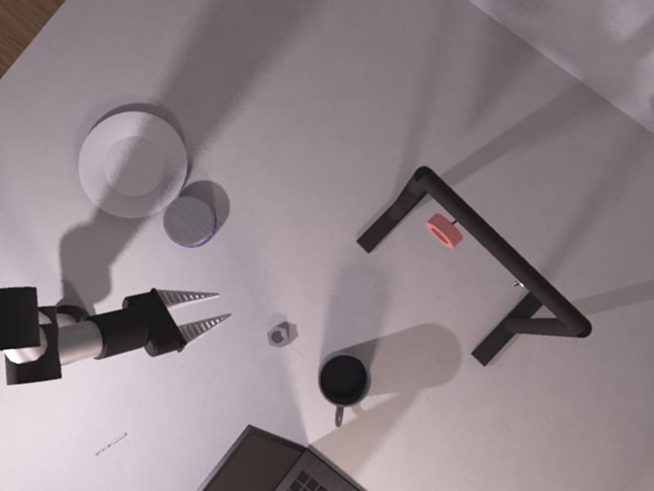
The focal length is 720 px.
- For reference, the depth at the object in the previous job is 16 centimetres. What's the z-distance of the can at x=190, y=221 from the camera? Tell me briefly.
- Looks like 118.7 centimetres.
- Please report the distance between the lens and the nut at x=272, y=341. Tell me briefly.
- 118.7 centimetres from the camera.
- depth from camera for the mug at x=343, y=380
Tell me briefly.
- Maybe 119.5 centimetres.
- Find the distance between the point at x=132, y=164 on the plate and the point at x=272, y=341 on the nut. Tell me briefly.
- They're about 38.2 centimetres apart.
